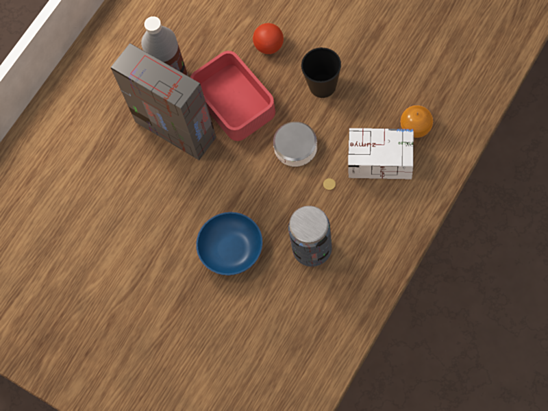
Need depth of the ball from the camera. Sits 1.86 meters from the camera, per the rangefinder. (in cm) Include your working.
Depth: about 186.0 cm (from the question)
So the depth is 186.0 cm.
